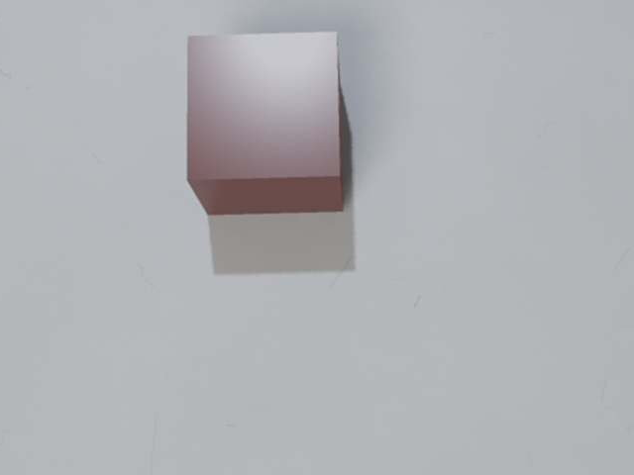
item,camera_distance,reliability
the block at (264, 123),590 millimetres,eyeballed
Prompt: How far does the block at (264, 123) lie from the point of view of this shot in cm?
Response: 27.2 cm

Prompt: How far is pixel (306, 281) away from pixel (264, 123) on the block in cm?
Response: 4.8 cm

